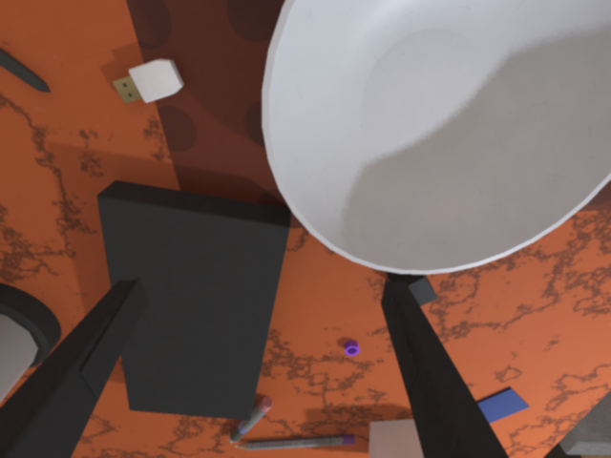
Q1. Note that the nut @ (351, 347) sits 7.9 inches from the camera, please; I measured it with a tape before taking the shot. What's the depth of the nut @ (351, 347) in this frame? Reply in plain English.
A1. Measured from the camera, the nut @ (351, 347) is 7.9 inches away.

